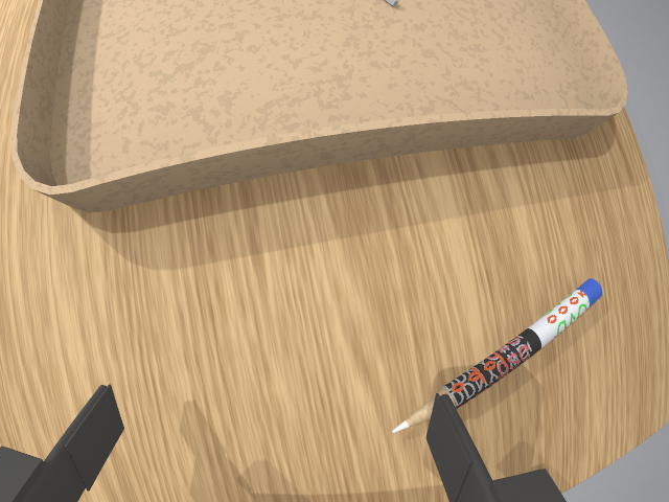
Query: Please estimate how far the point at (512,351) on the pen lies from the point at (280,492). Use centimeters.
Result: approx. 10.1cm
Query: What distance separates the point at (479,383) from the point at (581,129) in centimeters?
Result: approx. 12cm
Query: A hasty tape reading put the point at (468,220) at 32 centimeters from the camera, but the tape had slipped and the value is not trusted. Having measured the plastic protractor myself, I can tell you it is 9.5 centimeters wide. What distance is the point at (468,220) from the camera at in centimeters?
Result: approx. 14cm
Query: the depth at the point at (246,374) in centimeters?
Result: approx. 12.4cm
